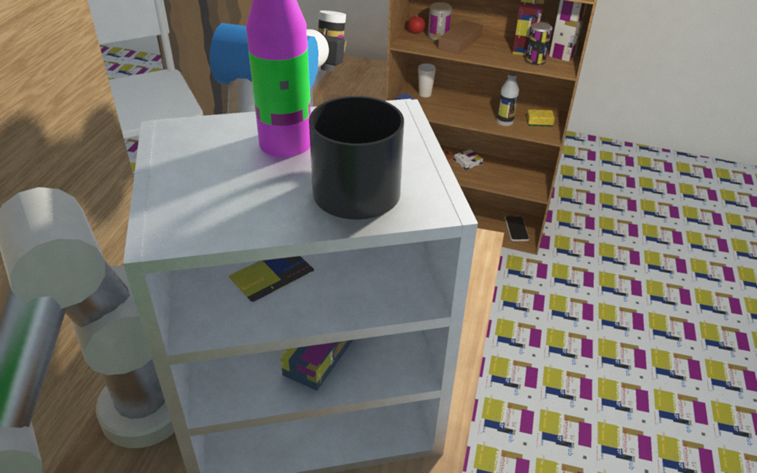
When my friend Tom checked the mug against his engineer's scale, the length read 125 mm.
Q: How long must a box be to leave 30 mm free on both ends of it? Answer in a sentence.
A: That would be 185 mm.
